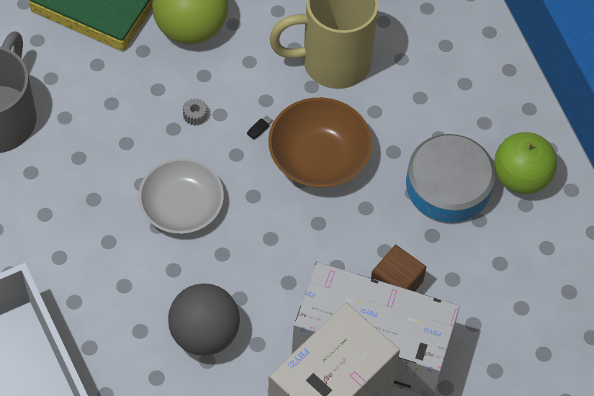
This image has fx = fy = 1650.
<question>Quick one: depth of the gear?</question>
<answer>1.68 meters</answer>
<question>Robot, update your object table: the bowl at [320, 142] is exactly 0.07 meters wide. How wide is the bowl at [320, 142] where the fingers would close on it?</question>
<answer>0.07 meters</answer>
